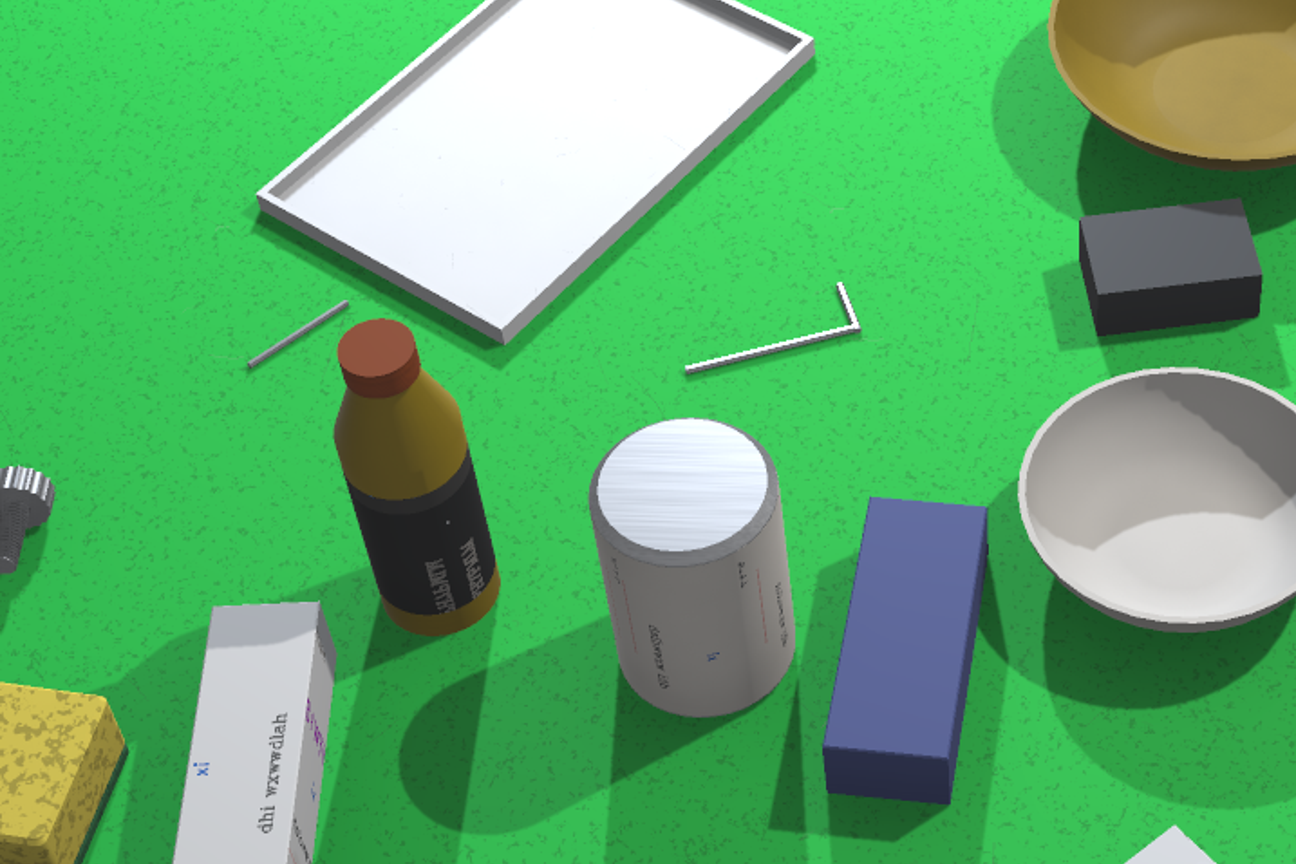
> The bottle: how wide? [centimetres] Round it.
5 cm
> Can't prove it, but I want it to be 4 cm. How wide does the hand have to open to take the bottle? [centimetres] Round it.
5 cm
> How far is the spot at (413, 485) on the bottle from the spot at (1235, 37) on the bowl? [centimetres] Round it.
51 cm
